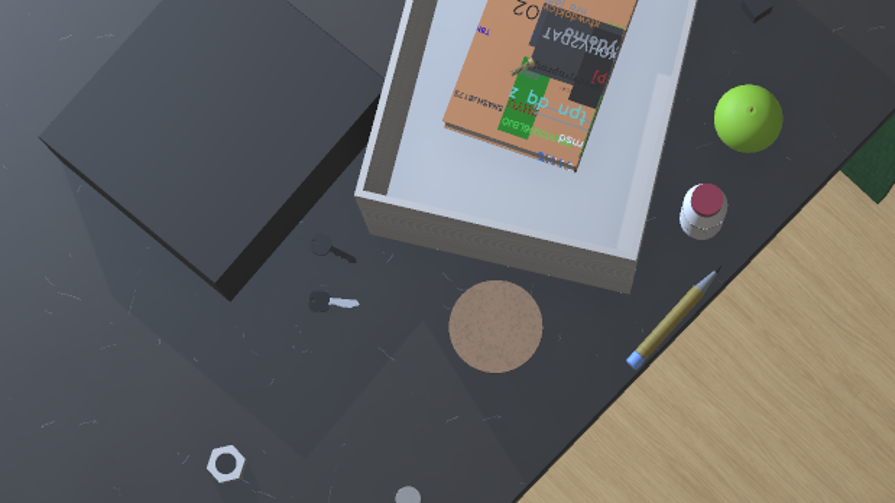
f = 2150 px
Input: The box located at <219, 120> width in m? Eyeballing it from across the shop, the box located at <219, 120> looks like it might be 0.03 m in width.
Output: approx. 0.24 m
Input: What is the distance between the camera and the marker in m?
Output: approx. 2.07 m
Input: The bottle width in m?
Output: approx. 0.04 m
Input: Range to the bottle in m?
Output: approx. 2.02 m
